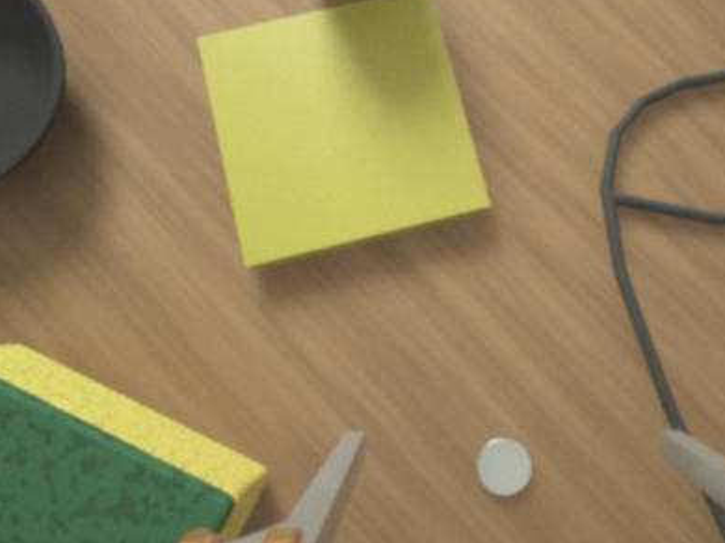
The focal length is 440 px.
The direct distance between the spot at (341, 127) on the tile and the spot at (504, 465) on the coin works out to 14.9 cm.
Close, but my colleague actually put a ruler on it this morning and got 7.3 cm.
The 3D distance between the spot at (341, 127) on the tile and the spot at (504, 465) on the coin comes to 7.3 cm.
